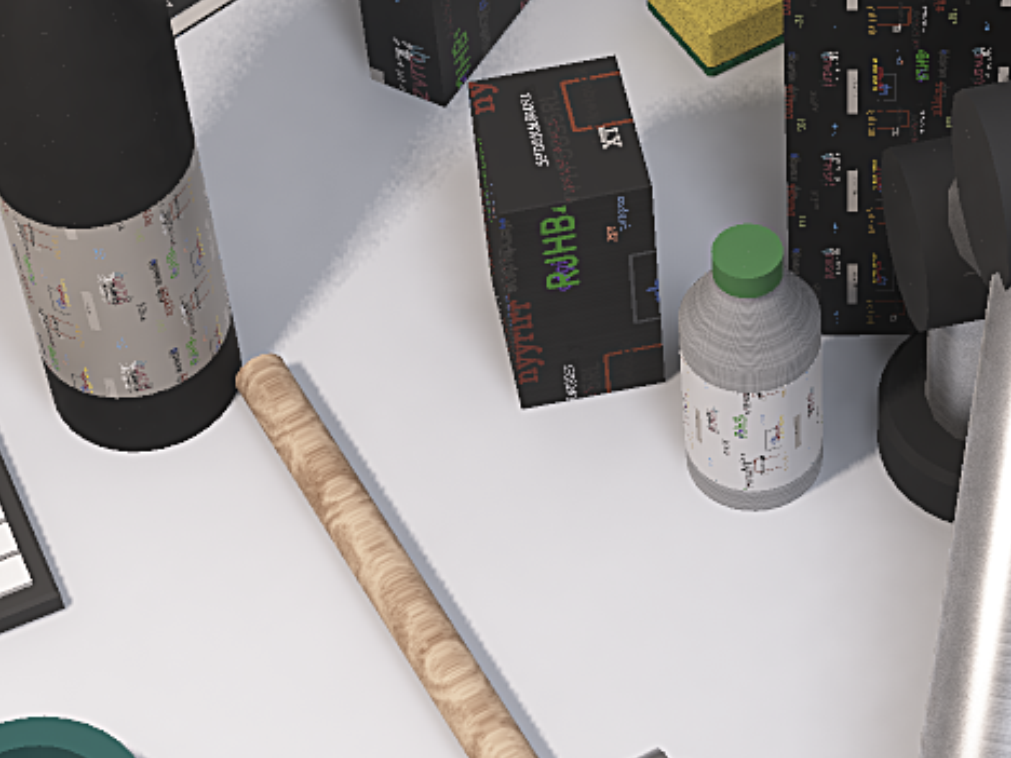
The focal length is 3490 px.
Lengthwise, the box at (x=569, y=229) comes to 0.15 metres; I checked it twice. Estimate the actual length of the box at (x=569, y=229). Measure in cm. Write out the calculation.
Real size = 15.0 cm (given)
There's nothing to calculate: the length is 15.0 cm.
